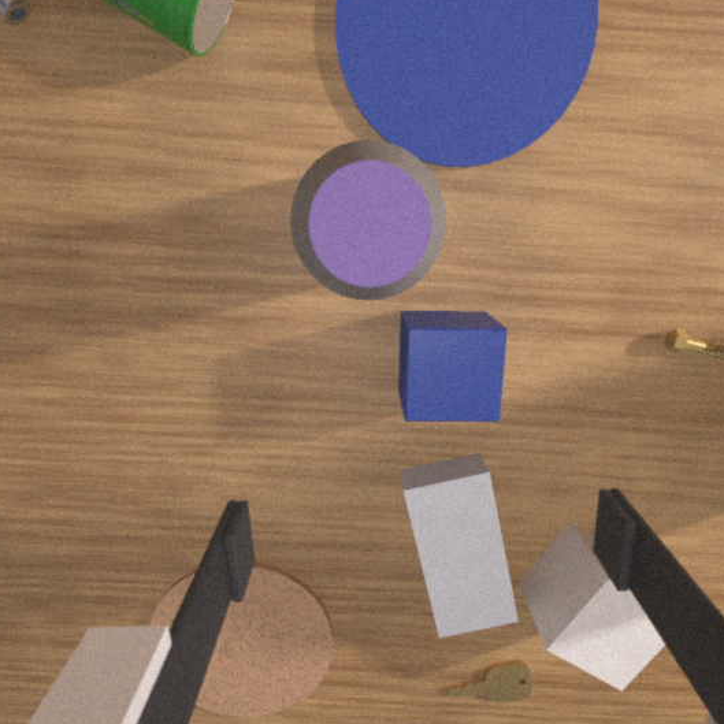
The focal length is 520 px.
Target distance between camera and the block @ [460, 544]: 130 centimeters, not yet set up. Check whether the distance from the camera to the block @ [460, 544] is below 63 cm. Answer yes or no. yes
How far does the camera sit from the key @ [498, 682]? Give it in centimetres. roughly 29.3 cm
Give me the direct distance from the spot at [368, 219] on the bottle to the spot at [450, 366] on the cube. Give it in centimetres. roughly 9.3 cm
